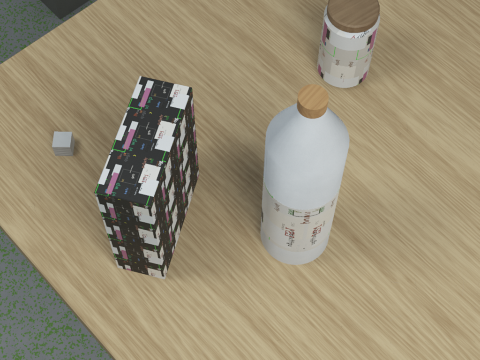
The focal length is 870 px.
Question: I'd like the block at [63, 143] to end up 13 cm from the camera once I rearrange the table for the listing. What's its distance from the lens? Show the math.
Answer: Actual span: about 2.8 cm
Endpoints: (52, 143), (74, 143)
Span in pixels = 74 - 52 = 22 px
Distance = focal length * actual span / span in pixels = 870 * 2.8 / 22 = 110.7 cm
